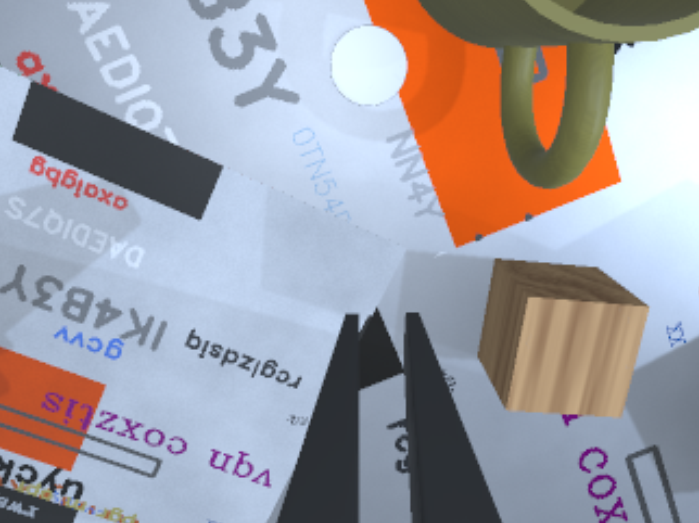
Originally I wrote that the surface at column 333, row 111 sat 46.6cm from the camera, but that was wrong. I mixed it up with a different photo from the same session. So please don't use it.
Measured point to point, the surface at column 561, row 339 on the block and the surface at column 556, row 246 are 4.5cm apart.
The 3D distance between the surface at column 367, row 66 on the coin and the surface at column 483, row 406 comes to 13.7cm.
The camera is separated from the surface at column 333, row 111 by 21.4cm.
